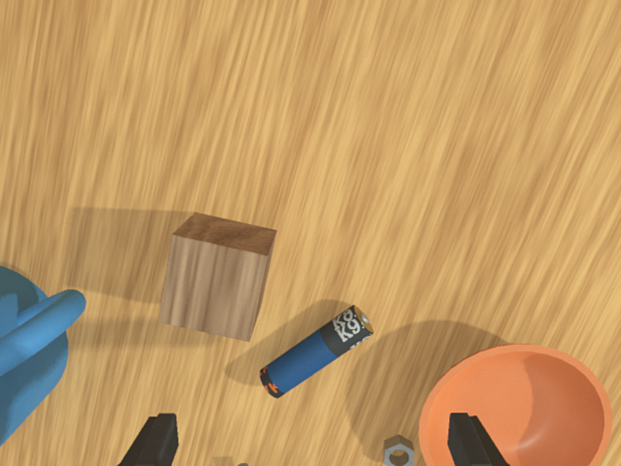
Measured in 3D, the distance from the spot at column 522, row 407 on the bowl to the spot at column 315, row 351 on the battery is 3.7 inches.
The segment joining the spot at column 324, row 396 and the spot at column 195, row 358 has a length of 2.3 inches.
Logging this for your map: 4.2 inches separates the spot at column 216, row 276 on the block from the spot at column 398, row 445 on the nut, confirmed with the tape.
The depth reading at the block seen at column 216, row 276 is 6.8 inches.
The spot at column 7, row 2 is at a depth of 7.2 inches.
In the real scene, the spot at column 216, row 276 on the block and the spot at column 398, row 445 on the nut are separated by 4.2 inches, point to point.
